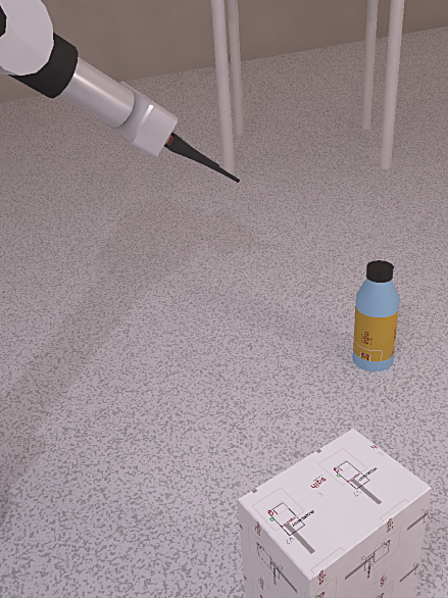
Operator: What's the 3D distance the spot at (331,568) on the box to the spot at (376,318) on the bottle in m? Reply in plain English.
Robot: It's about 0.383 m.
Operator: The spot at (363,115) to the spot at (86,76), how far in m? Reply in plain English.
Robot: It's about 1.259 m.
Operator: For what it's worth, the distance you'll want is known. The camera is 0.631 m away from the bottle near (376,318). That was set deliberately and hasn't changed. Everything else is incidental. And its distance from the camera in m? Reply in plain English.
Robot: It's 0.631 m away.
